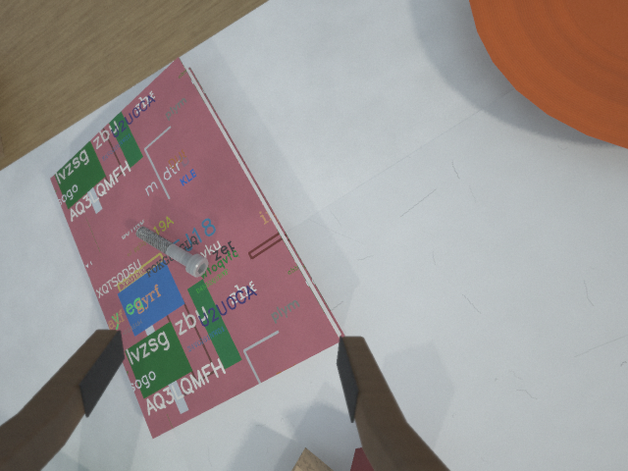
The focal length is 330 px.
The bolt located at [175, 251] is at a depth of 23 centimetres.
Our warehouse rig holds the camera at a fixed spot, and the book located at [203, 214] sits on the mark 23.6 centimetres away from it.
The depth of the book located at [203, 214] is 23.6 centimetres.
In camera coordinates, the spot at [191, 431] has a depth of 24.6 centimetres.
